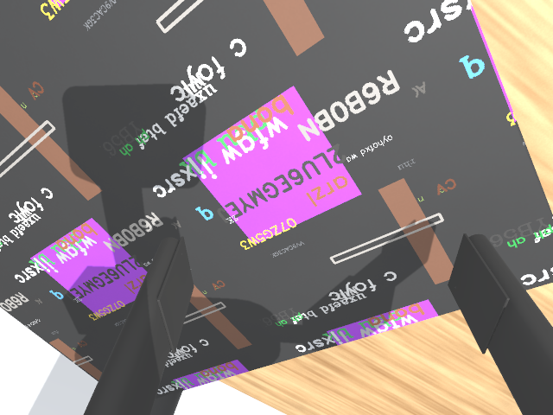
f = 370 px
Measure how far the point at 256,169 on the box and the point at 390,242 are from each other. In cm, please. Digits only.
5.9
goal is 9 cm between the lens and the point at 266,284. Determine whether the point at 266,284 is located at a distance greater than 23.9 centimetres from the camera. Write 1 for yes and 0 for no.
0
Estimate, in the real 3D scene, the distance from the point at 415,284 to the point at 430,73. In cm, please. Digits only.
8.4
